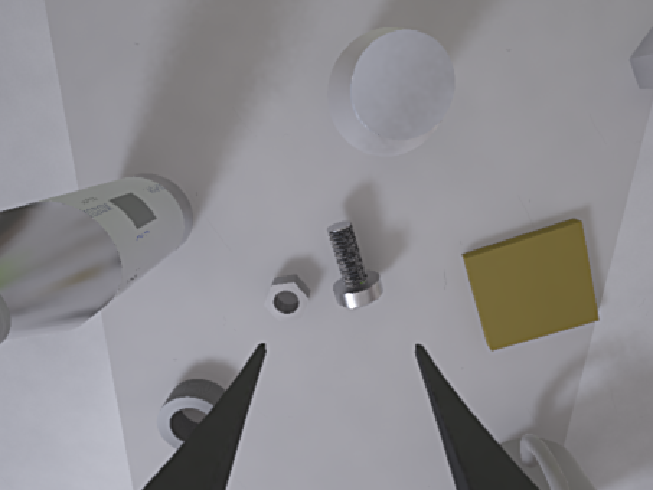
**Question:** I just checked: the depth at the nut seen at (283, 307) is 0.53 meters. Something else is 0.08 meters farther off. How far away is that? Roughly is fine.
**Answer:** That comes to 0.61 meters.

